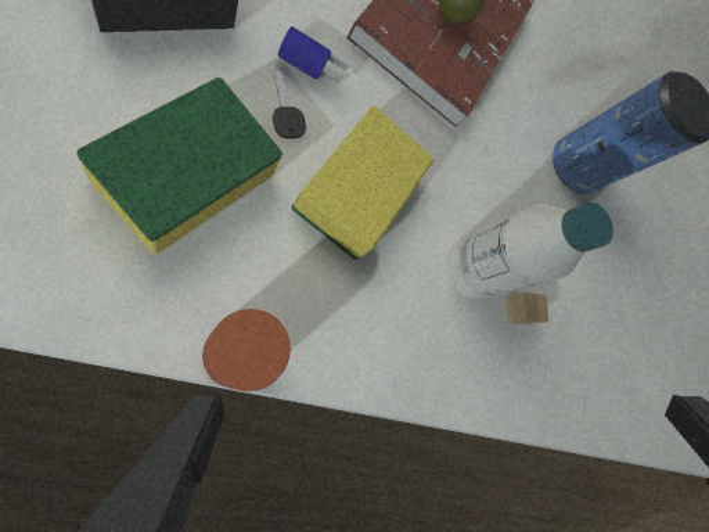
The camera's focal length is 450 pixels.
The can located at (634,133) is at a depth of 38.3 cm.
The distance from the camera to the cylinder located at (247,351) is 25.3 cm.
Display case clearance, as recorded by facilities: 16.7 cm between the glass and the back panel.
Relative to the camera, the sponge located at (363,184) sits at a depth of 33.9 cm.
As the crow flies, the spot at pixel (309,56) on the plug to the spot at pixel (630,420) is 44.4 cm.
